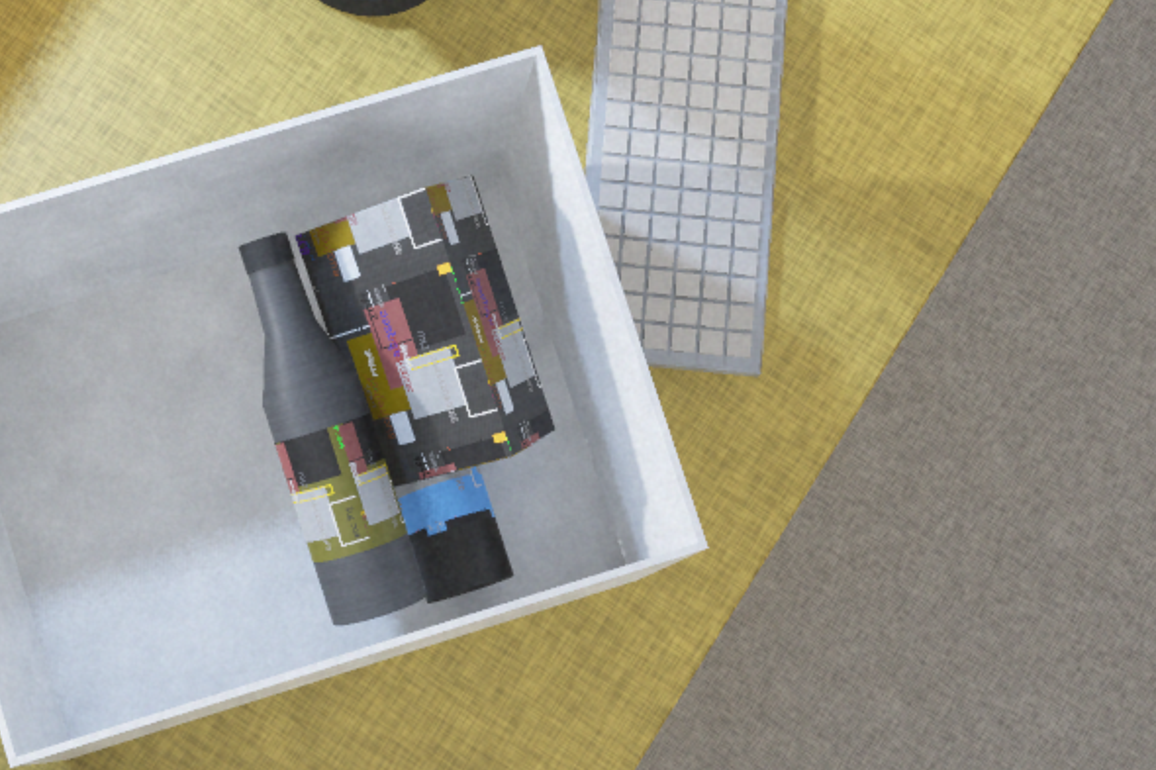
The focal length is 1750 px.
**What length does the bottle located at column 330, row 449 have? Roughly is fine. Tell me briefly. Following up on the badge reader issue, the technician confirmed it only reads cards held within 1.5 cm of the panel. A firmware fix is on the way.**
Along its longest axis, the bottle located at column 330, row 449 measures 23 cm.

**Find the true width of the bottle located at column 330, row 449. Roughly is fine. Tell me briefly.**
Width-wise, the bottle located at column 330, row 449 comes in at 6 cm.

